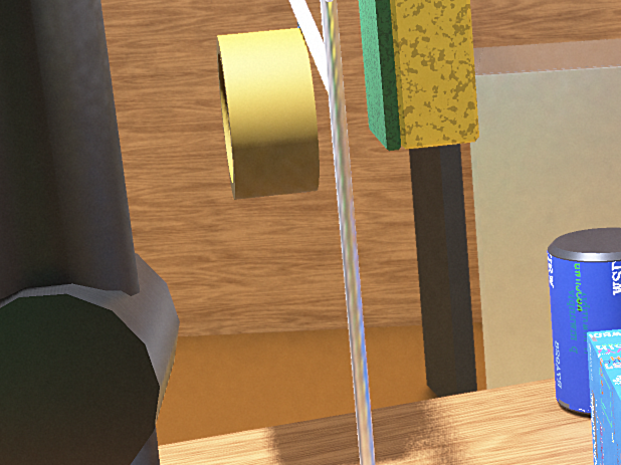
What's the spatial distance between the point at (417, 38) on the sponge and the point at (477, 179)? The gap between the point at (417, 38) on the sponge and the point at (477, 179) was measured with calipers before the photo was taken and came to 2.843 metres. The stated value is 2.843 metres.
